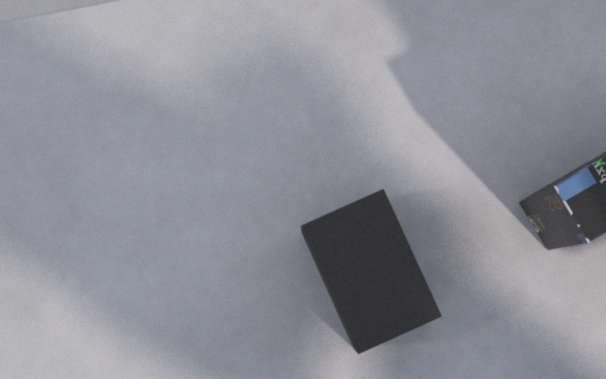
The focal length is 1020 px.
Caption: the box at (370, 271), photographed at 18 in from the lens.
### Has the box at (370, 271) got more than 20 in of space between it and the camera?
no

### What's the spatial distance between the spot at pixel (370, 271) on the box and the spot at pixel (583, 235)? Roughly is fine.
Straight line: 4 in.

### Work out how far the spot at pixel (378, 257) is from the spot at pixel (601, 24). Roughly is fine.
7 in

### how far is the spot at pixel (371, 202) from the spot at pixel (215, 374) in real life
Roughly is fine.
It comes to 5 in.

